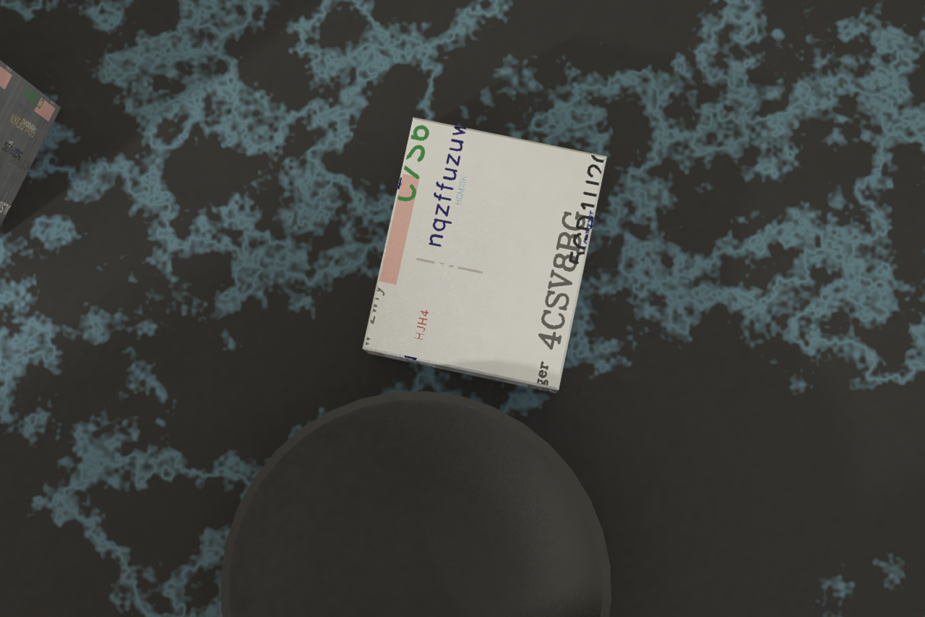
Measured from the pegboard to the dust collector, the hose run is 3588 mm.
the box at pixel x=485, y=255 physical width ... 73 mm.
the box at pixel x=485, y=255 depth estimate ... 546 mm.
